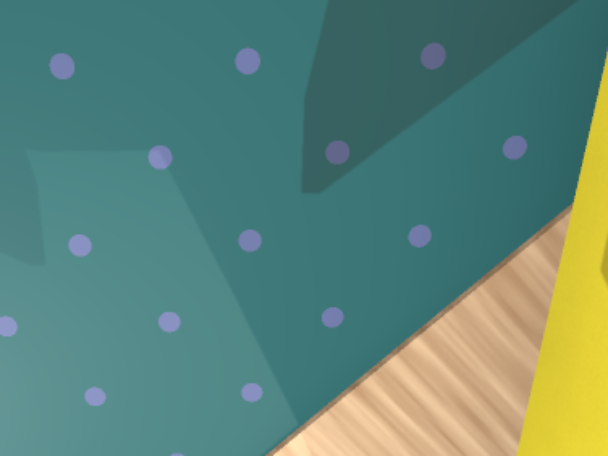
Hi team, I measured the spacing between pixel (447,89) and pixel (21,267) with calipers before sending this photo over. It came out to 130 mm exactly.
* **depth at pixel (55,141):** 163 mm.
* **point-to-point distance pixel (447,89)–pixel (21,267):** 130 mm.
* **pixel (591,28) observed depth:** 177 mm.
